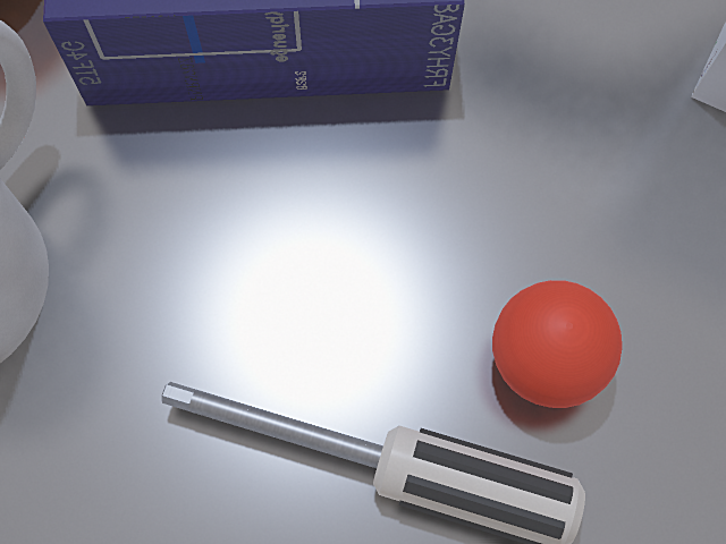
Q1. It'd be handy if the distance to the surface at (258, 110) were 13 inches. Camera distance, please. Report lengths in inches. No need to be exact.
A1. 15

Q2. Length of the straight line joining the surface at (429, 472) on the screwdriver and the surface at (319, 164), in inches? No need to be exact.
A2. 5

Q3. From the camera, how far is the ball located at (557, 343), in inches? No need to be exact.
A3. 12

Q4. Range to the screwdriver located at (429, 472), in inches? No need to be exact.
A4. 12

